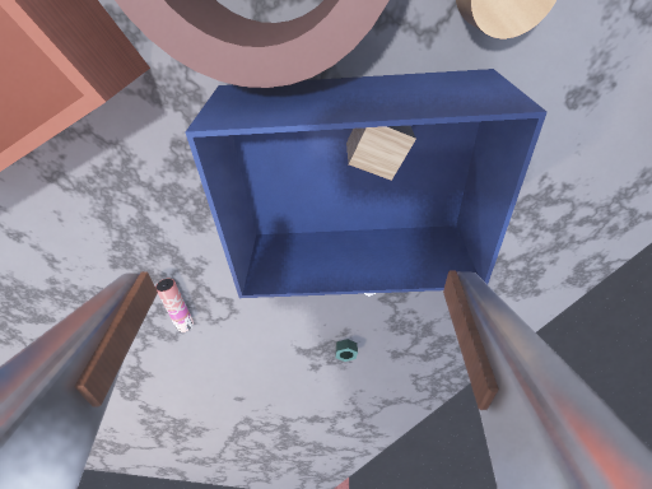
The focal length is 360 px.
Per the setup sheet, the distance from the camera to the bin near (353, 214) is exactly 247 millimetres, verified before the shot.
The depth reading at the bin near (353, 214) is 247 millimetres.
